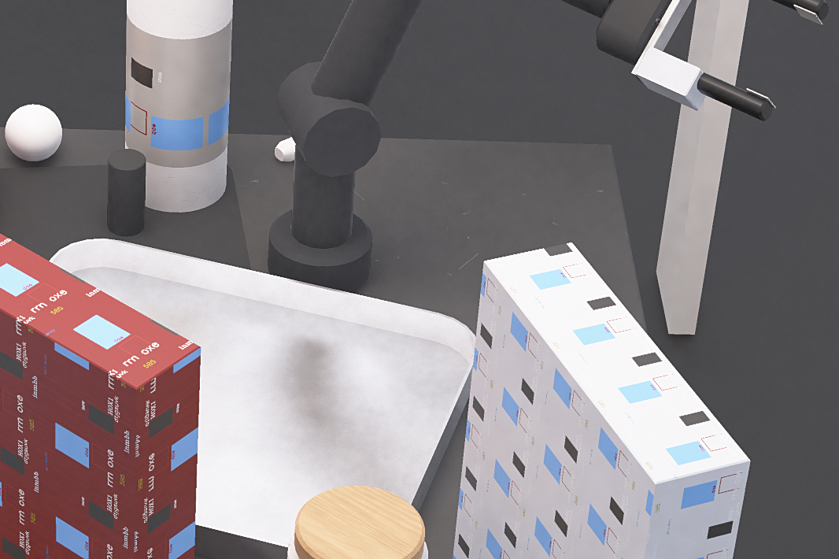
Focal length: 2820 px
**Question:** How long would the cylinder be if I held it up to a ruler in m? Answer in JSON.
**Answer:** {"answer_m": 0.06}

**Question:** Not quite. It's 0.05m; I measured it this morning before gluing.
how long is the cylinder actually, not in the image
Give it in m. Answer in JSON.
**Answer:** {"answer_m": 0.05}

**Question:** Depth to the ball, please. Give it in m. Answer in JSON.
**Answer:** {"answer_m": 1.63}

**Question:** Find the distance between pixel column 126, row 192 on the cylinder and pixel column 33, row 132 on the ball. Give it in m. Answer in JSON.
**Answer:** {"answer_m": 0.09}

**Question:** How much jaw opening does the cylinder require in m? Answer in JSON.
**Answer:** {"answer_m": 0.02}

